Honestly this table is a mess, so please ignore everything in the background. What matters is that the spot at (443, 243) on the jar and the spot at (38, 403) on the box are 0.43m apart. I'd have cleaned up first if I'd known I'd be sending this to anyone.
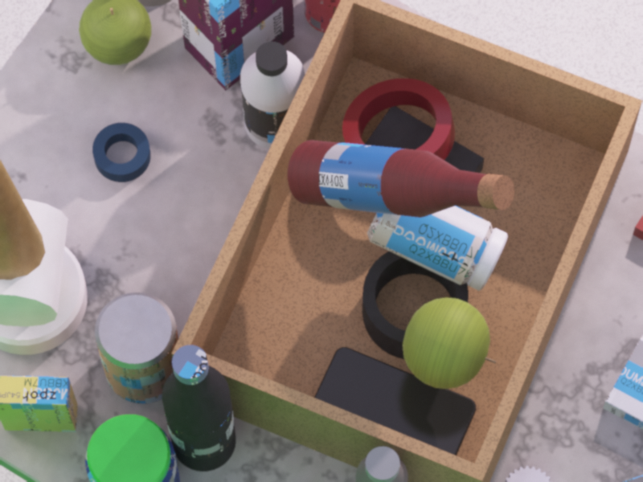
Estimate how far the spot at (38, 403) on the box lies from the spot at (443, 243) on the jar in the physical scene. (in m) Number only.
0.43

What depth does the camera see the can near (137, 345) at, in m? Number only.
2.37

